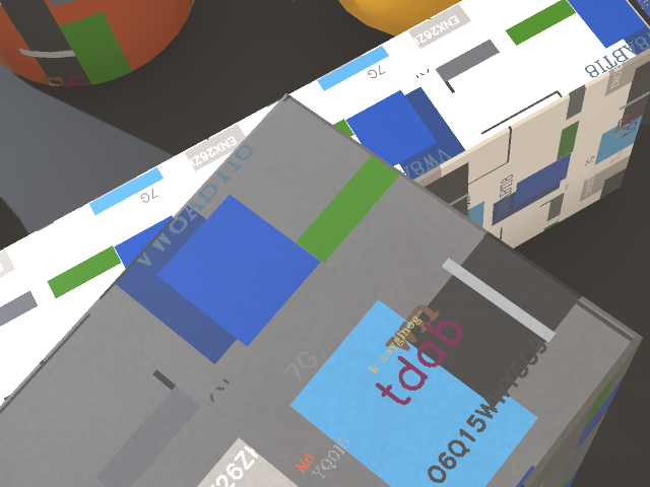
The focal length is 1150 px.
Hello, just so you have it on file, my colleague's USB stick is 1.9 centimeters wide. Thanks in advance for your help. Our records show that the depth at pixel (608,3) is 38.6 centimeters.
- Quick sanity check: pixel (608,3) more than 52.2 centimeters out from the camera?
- no
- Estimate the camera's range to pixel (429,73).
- about 38.3 centimeters
